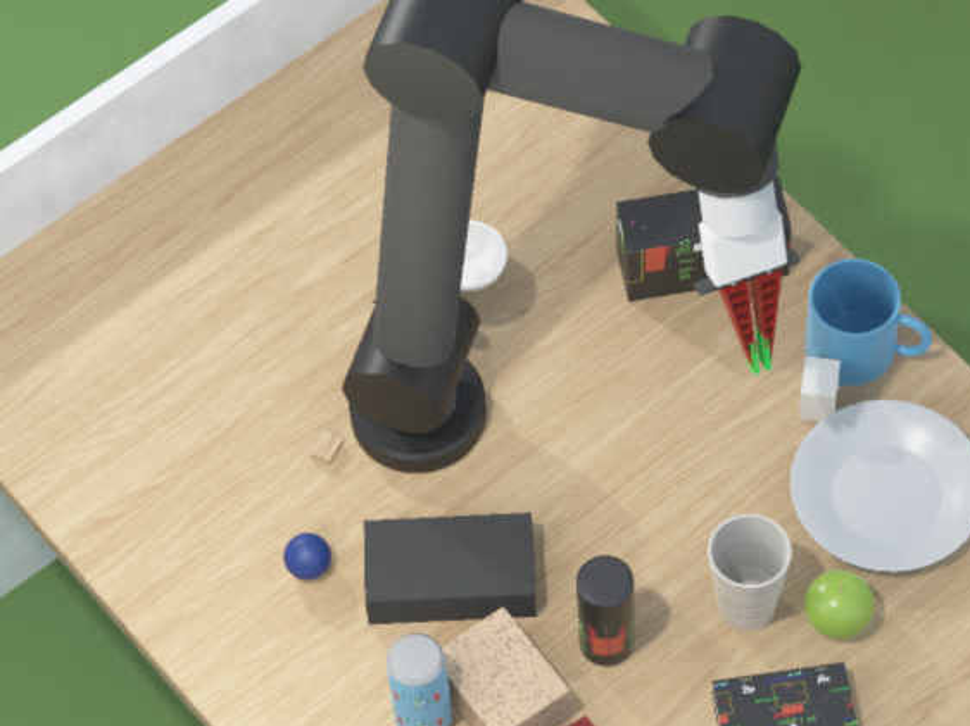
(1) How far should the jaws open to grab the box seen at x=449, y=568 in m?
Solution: 0.1 meters
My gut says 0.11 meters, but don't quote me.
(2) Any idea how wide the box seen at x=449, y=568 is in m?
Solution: 0.1 meters
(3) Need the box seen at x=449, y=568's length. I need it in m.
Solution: 0.16 meters
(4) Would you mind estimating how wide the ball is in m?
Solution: 0.04 meters
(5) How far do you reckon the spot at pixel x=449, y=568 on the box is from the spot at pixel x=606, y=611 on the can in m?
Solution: 0.18 meters
